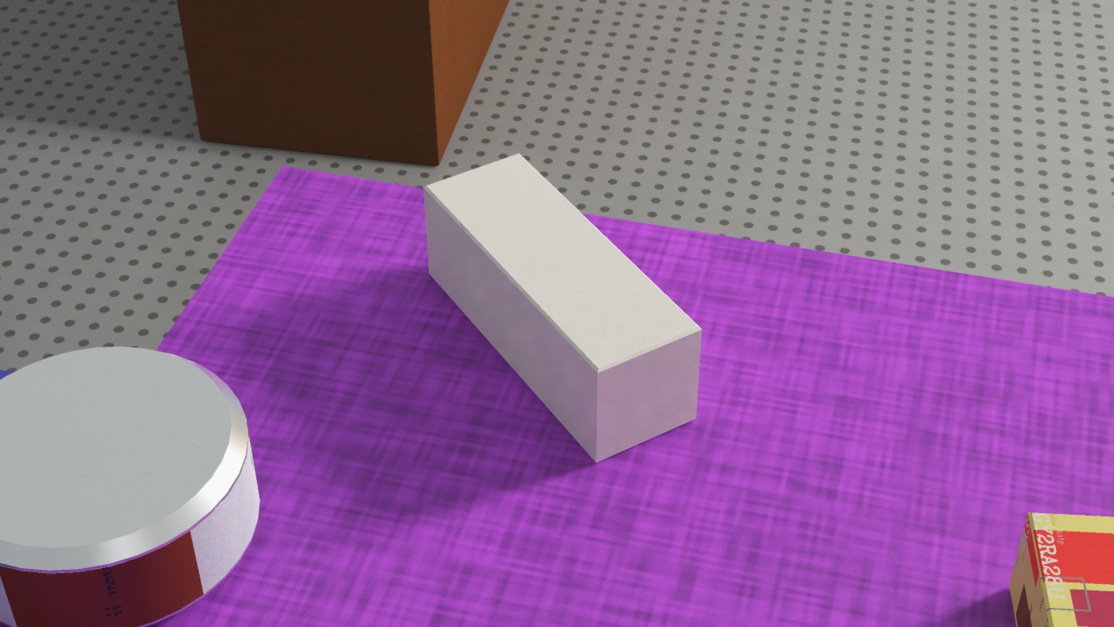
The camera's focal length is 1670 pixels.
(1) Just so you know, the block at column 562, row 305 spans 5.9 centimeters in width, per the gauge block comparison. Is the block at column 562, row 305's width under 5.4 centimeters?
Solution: No
